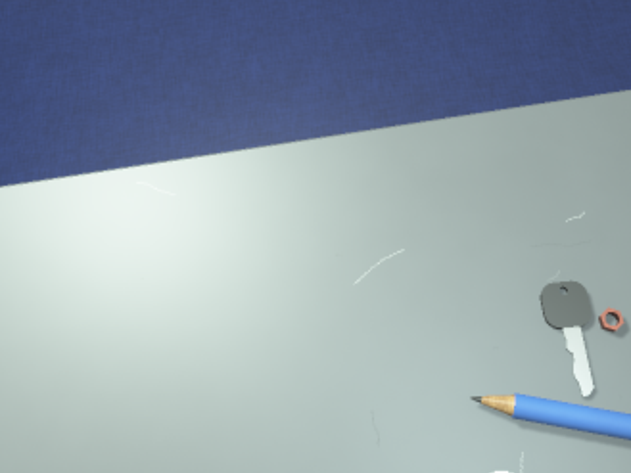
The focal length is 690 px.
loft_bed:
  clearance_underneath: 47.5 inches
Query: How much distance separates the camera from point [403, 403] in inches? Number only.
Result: 12.7
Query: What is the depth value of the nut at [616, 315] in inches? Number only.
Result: 12.5
